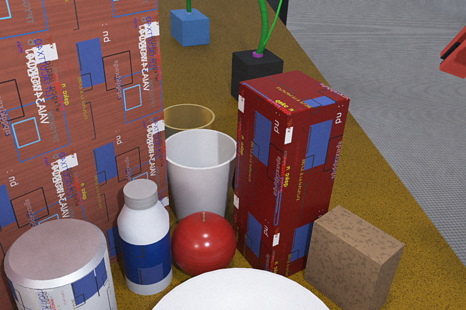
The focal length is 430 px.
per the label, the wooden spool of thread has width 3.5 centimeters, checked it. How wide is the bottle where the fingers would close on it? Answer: 4.6 centimeters or so.
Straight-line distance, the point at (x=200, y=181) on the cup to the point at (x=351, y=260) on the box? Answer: The distance is about 17.2 centimeters.
